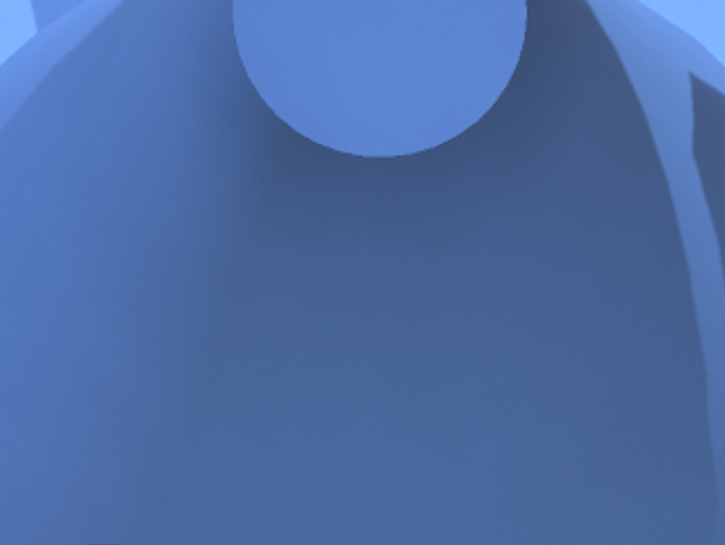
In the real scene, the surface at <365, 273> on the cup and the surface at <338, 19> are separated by 4.5 centimetres, point to point.
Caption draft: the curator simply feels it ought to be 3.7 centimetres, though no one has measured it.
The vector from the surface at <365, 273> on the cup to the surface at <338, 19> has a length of 4.5 centimetres.
